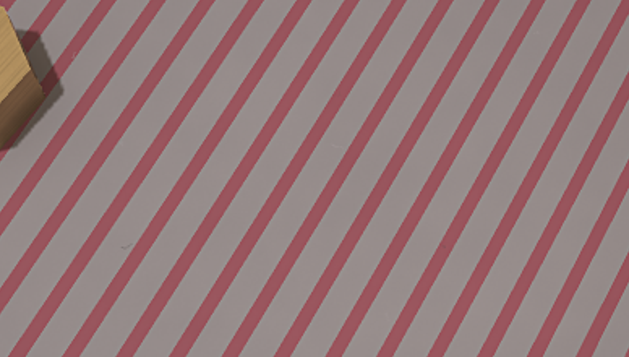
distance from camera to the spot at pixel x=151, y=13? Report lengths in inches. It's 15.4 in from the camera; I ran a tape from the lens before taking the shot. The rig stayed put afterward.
15.4 in

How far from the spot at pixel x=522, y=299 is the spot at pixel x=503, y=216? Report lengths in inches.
Around 1.1 in

